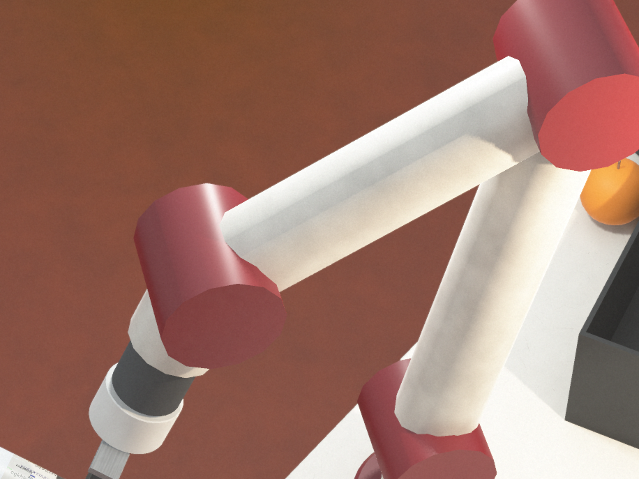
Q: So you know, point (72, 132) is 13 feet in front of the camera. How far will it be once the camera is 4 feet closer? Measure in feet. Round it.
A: 9
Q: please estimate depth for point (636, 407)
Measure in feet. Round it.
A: 8
